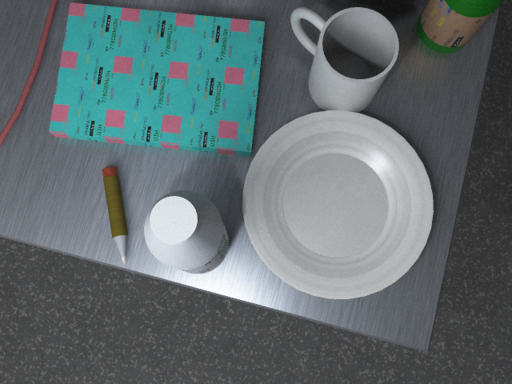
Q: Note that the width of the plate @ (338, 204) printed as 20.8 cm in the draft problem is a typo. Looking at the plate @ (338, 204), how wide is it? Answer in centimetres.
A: 17.2
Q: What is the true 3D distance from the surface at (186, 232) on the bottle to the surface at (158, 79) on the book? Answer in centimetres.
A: 22.8
